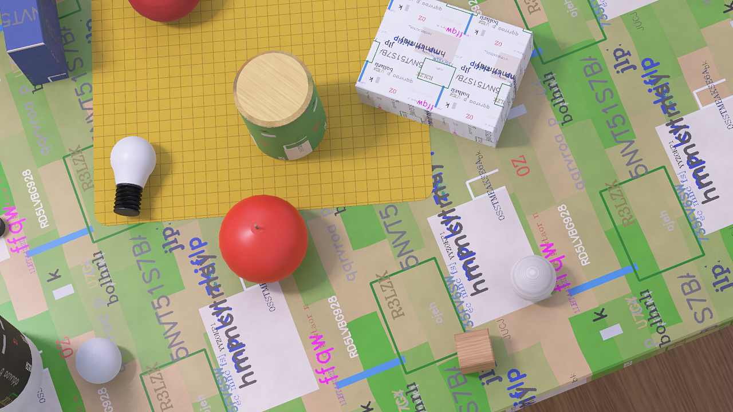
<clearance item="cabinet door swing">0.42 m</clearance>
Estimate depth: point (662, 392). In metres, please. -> 2.45
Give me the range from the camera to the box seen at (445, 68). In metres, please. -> 1.85
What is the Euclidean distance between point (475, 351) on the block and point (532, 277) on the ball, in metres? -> 0.09
